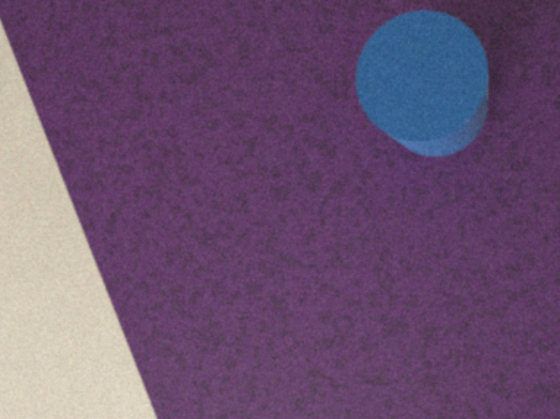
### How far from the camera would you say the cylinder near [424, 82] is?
The cylinder near [424, 82] sits about 170 mm away.

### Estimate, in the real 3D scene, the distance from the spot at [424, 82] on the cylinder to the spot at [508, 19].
Approximately 64 mm.

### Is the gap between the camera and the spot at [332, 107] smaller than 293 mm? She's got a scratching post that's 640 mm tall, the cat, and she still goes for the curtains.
Yes

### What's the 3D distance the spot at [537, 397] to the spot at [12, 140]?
Looks like 207 mm.

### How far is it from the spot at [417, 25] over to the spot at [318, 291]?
Around 99 mm, point to point.

